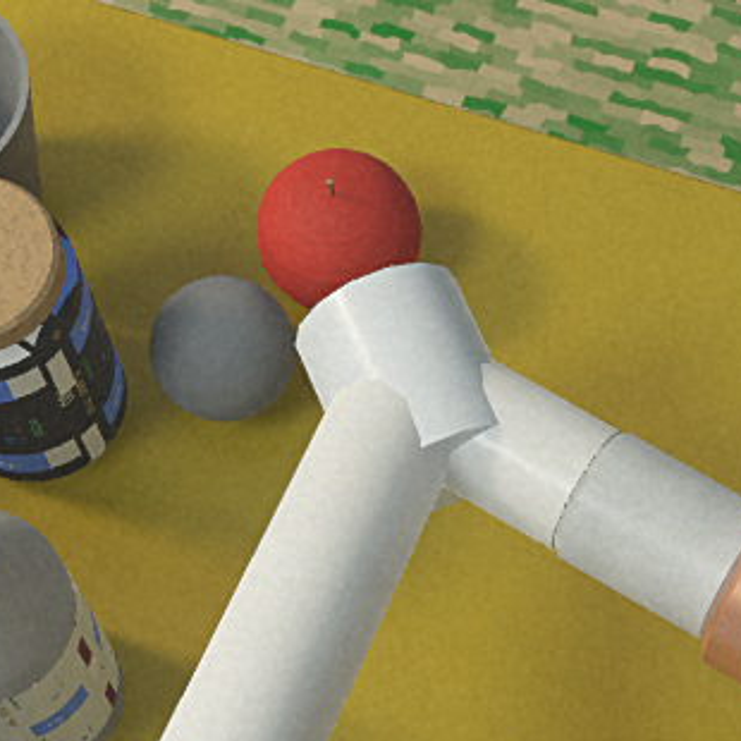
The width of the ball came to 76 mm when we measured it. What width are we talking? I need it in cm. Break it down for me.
True size ≈ 7.6 cm (from the question)
So the width is 7.6 cm.
